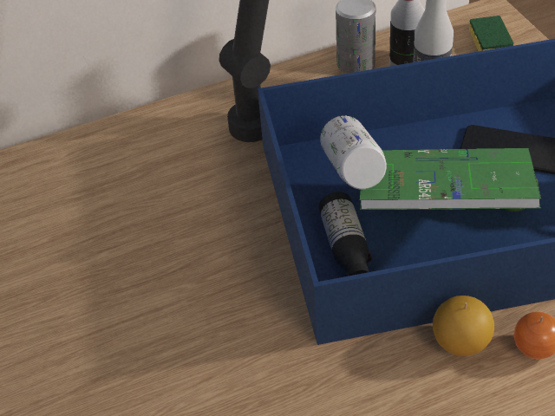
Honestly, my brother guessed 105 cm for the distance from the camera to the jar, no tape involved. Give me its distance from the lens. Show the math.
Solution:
Actual size ≈ 6.3 cm
Edges: (333, 165), (372, 139)
Apparent size = sqrt((372 - 333)^2 + (165 - 139)^2) = 47 px
Focal length ≈ 1000 px
Depth = focal length * actual size / apparent size = 1000 * 6.3 / 47 = 134.0 cm
